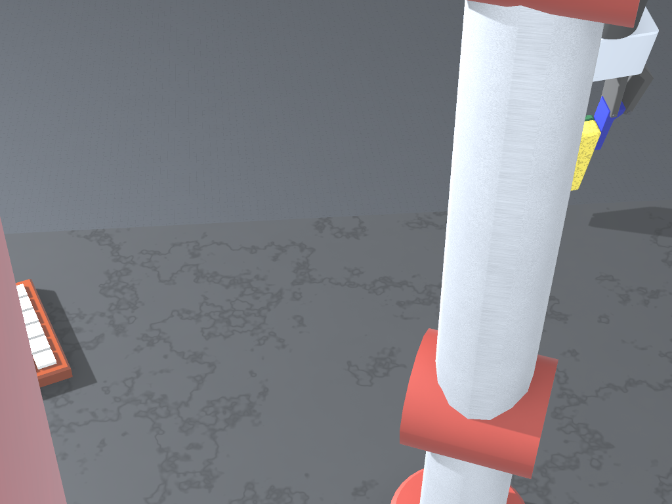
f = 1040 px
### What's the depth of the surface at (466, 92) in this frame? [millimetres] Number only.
479

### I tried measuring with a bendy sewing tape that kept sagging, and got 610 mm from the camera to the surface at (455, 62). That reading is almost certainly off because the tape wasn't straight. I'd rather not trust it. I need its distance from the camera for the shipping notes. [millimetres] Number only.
2907

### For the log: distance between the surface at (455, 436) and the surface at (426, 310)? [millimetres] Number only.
335

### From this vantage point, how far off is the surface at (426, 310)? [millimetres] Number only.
982

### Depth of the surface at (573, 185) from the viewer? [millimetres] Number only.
1068

